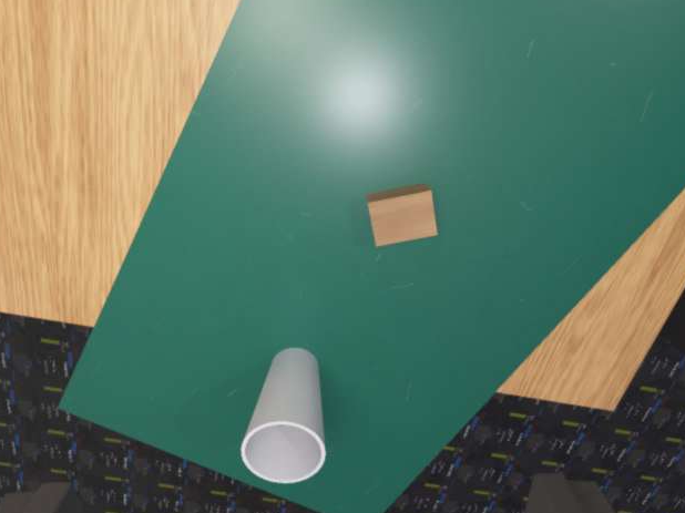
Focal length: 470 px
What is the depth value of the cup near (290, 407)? 398 mm
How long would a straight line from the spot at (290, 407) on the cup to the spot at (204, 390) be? 155 mm
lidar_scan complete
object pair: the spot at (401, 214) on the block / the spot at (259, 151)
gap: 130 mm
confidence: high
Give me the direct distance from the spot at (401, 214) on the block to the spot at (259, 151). 130 mm
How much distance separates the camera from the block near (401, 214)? 396 mm
